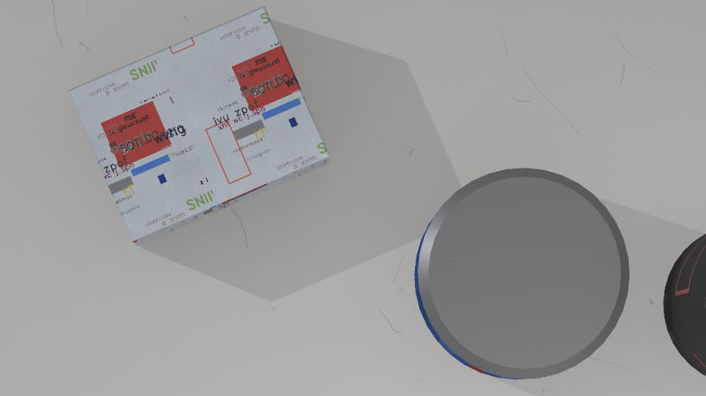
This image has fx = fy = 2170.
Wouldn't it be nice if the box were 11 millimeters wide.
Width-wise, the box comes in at 87 millimeters.
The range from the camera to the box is 874 millimeters.
